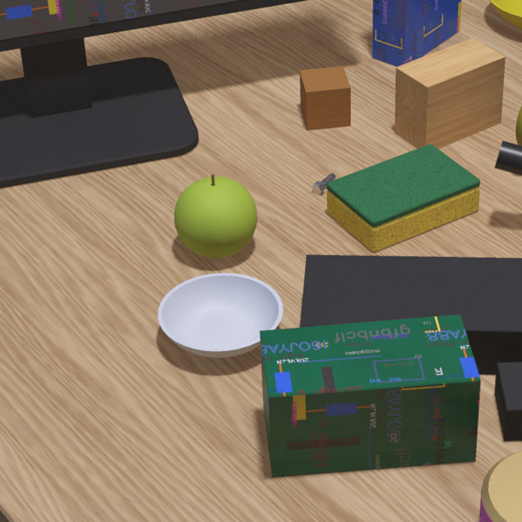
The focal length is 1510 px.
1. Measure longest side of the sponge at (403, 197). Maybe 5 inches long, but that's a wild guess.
around 4.4 inches
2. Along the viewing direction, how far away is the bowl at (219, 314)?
around 44 inches
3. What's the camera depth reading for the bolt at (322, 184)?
around 48.7 inches
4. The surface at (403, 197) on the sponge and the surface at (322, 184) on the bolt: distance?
around 3.3 inches
